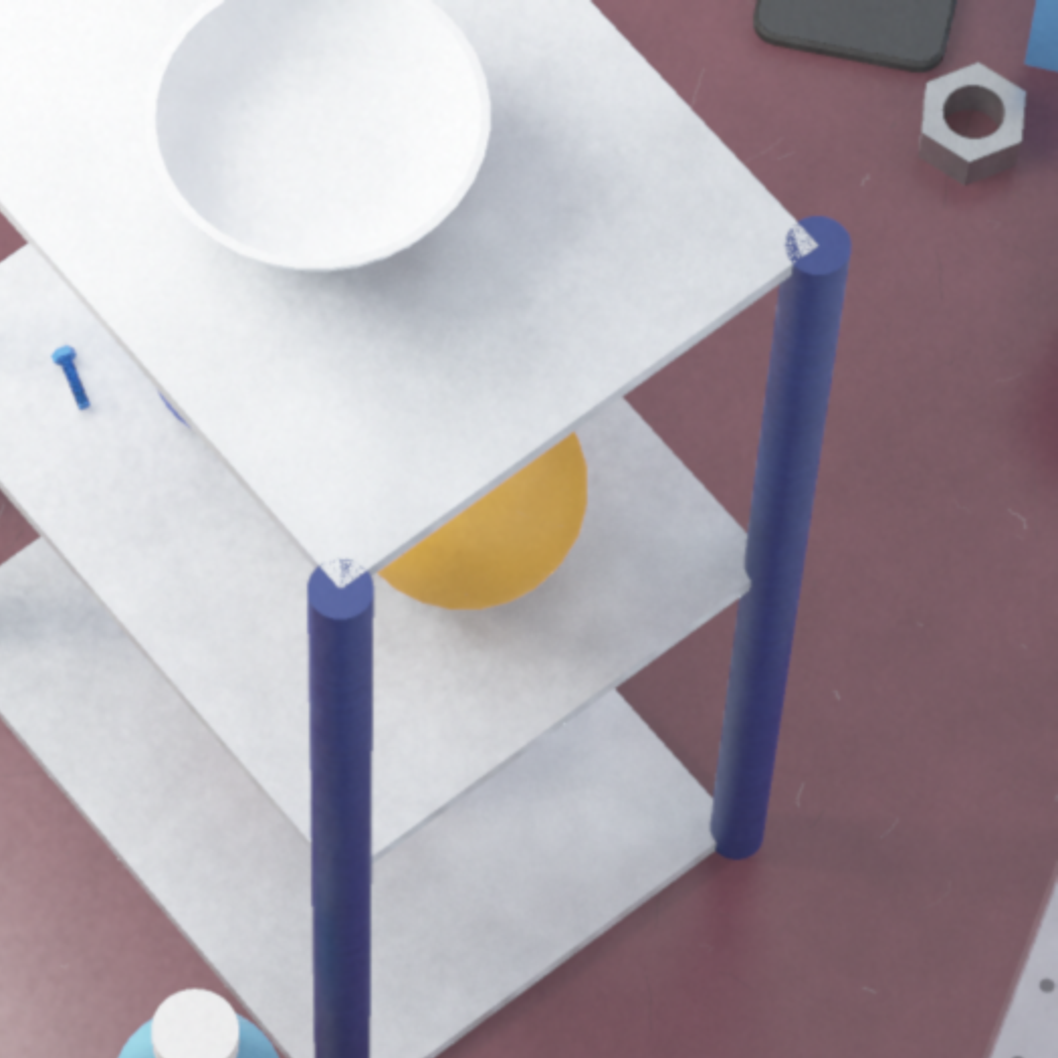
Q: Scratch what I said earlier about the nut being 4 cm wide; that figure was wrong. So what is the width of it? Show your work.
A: Depth ≈ 258.9 cm
Edges: (921, 119), (1020, 129)
Span in pixels = √((1020 − 921)² + (129 − 119)²) = 100 px
Focal length ≈ 6590 px
True span = depth × span in pixels / focal length = 258.9 × 100 / 6590 = 3.9 cm
